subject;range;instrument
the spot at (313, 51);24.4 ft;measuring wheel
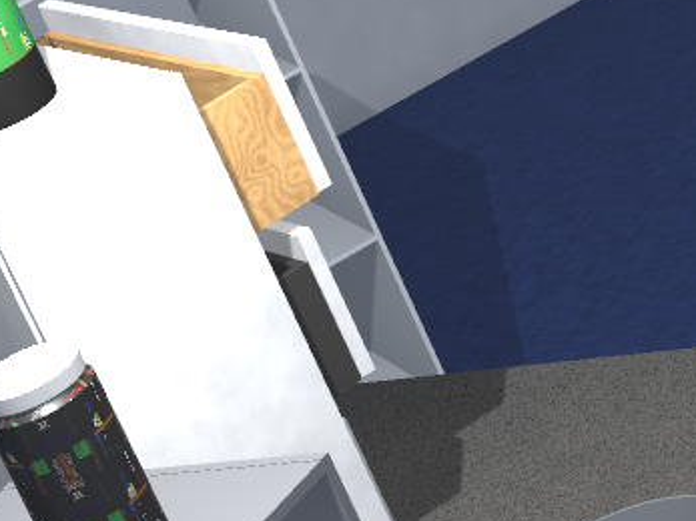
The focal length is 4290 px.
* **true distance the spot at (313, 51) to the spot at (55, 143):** 12.8 ft
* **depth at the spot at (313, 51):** 24.4 ft
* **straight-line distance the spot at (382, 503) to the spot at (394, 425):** 1.3 ft
